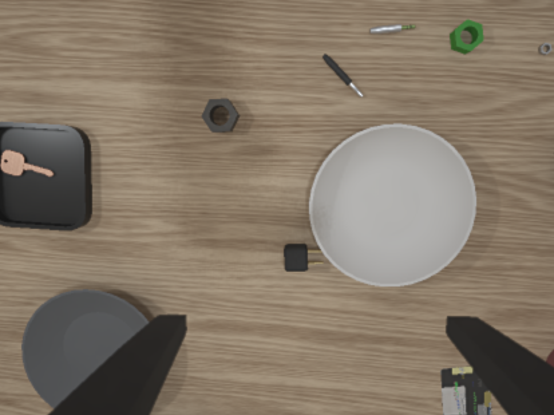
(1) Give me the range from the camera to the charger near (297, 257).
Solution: 39.6 cm
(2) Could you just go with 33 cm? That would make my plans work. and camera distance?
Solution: 39.6 cm
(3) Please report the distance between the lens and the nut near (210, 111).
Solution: 39.1 cm
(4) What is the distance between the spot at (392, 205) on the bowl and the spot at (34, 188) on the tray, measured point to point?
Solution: 39 cm
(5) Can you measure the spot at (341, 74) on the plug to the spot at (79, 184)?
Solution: 30.2 cm
